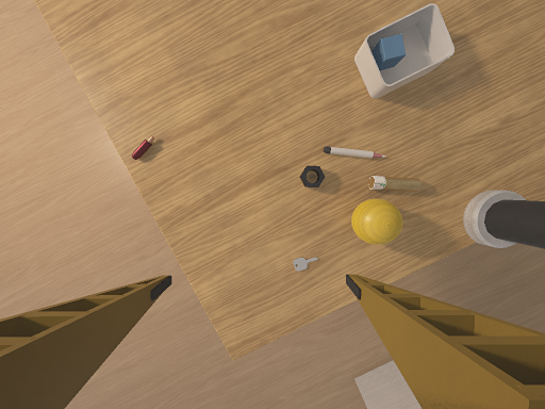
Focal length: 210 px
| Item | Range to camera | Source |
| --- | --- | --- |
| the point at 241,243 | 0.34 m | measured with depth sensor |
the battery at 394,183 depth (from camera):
0.31 m
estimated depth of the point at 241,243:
0.34 m
